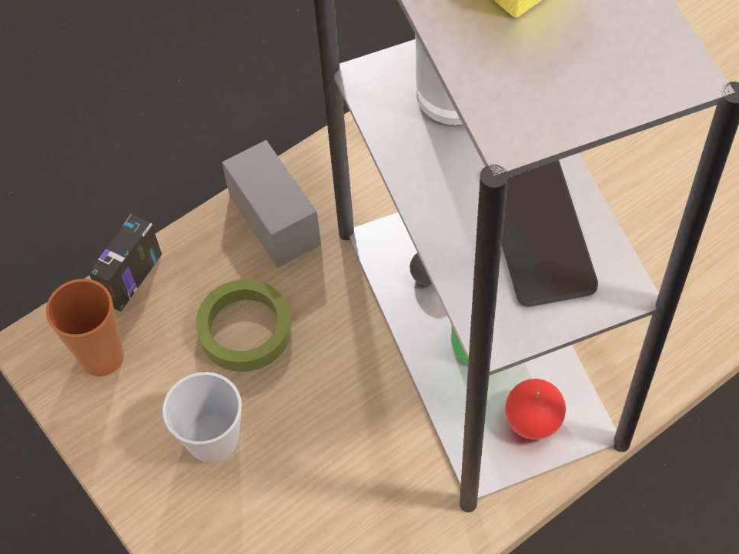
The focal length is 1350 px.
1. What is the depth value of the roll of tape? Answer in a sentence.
It's about 149 cm away.
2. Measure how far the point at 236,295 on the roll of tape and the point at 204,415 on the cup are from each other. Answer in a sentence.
It comes to 14 cm.
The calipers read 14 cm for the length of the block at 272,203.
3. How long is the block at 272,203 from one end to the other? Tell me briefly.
Based on your figure, 14 cm.
